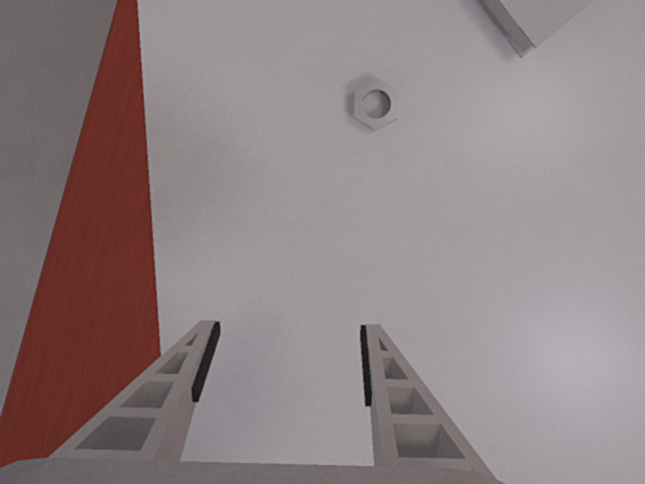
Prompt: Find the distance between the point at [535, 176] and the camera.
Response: 10.6 inches

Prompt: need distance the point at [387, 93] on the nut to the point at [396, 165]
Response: 1.3 inches

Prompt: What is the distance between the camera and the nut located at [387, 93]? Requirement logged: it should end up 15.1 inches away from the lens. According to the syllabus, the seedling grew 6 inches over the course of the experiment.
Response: 10.2 inches

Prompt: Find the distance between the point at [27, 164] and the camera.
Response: 47.8 inches

